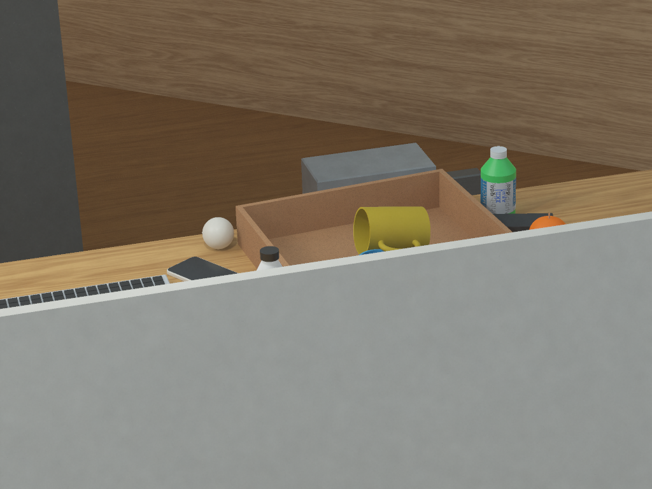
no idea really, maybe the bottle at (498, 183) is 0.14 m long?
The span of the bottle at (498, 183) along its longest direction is 0.12 m.
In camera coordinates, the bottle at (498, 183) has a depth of 3.18 m.
